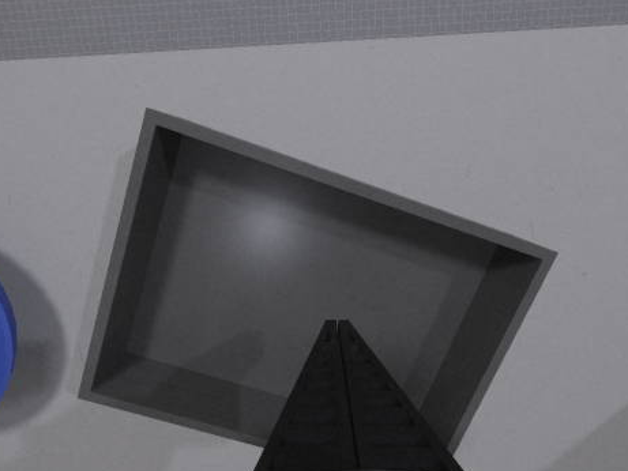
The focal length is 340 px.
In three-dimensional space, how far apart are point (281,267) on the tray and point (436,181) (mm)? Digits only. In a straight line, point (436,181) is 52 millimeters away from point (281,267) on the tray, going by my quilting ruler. 52
